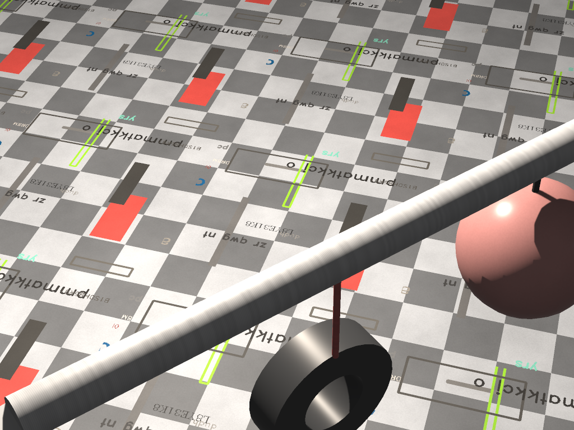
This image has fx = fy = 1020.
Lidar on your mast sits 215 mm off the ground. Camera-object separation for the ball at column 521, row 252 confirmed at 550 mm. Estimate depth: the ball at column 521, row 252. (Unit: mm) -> 550 mm
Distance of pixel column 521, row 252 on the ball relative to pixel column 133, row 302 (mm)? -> 408 mm
